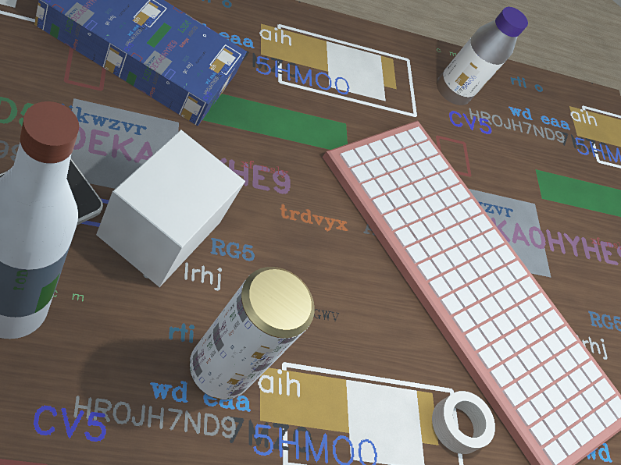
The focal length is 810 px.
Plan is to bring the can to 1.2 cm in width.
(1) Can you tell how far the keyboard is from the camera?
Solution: Roughly 75.6 cm.
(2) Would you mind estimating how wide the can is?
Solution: Roughly 5.1 cm.
